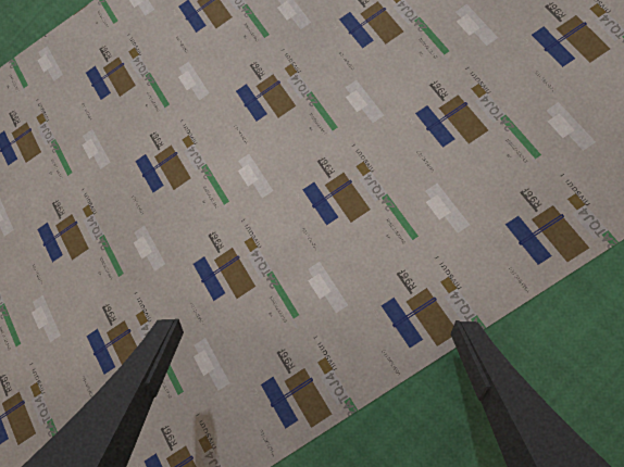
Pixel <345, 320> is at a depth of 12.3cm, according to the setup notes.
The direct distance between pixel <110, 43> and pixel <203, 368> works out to 16.5cm.
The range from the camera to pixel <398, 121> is 13cm.
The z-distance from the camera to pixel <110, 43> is 15.4cm.
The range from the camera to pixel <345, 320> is 12.3cm.
